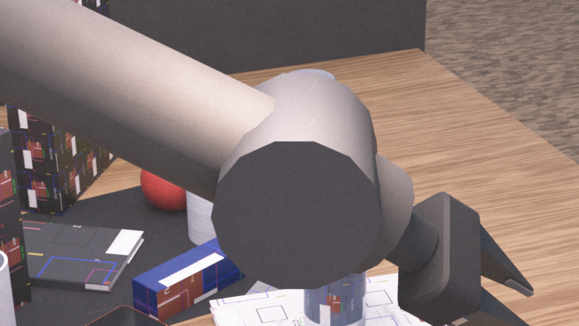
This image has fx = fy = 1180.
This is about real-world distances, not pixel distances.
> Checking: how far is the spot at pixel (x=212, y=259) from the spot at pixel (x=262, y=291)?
6.5 cm
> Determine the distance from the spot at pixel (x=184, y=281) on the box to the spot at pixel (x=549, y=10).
335.9 cm
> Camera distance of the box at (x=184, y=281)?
124.2 cm
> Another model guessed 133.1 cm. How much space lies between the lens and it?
124.2 cm
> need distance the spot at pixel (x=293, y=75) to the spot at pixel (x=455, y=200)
15.6 cm
